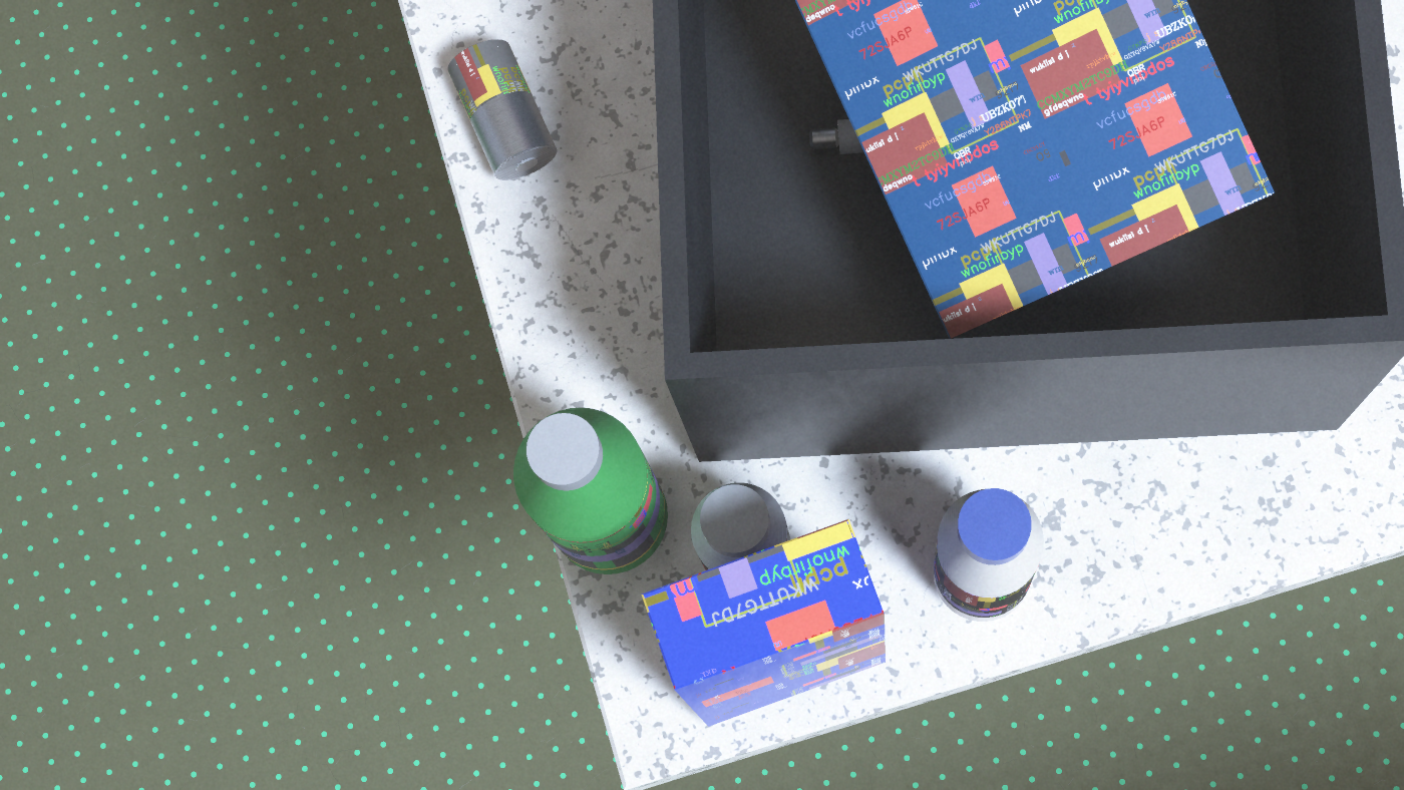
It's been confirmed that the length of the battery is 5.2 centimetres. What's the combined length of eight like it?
41.6 centimetres
